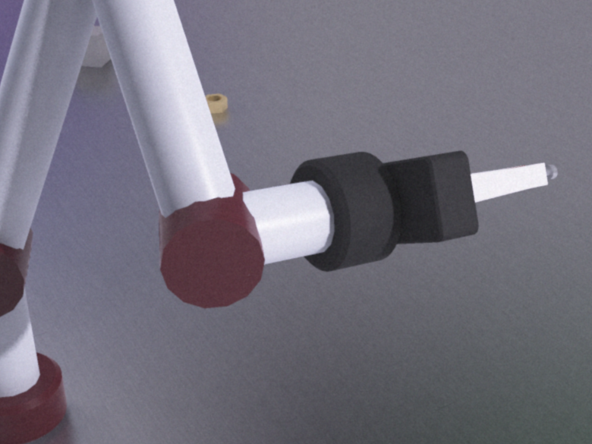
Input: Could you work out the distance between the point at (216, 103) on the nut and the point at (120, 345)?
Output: 17.9 in
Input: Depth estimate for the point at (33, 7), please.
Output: 23.8 in
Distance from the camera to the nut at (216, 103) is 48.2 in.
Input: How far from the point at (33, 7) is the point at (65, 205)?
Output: 18 in
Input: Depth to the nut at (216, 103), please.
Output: 48.2 in
